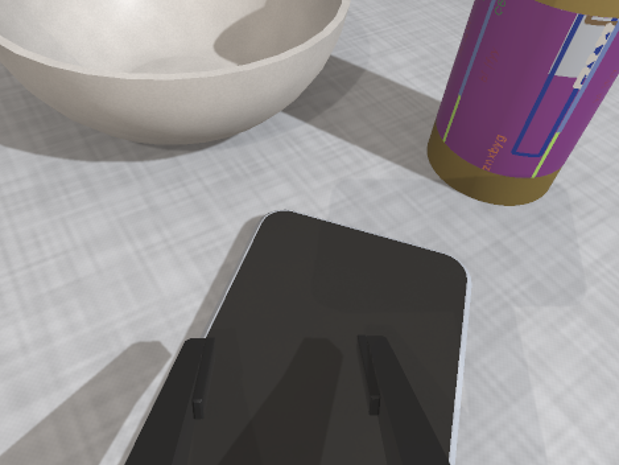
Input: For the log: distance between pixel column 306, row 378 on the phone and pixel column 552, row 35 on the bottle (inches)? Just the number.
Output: 4.7
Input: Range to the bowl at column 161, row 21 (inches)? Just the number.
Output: 9.6
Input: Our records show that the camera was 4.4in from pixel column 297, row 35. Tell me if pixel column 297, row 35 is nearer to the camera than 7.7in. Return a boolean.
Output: True
